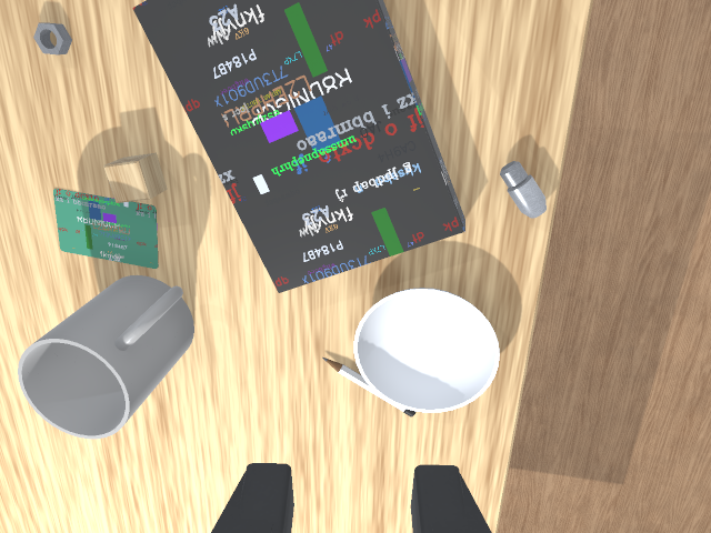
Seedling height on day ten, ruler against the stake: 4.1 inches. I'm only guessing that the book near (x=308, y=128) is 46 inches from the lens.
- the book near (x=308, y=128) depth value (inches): 14.1
